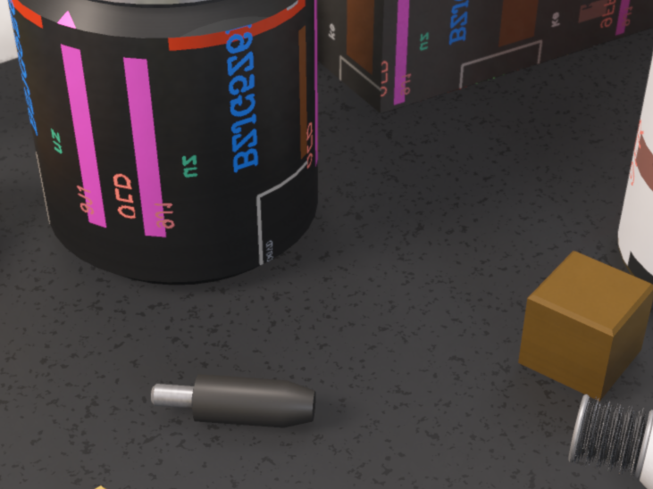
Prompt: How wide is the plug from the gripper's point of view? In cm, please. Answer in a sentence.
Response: My estimate is 1.1 centimeters.

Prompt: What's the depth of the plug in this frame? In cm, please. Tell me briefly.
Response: 30.2 centimeters.

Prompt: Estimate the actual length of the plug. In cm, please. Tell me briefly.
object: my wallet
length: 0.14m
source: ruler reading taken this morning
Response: Maybe 4 centimeters.

